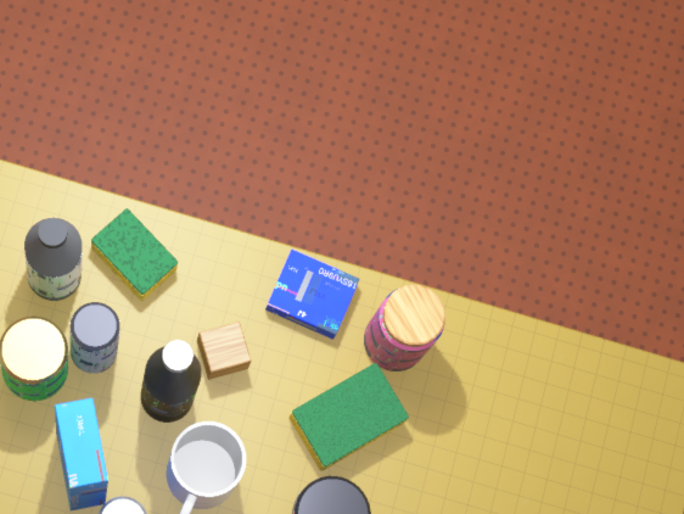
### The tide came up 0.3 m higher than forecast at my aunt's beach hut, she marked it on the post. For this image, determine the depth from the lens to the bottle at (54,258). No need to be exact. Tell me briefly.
About 2 m.

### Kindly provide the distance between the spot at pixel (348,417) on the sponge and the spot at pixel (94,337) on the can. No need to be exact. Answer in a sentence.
It's about 0.3 m.

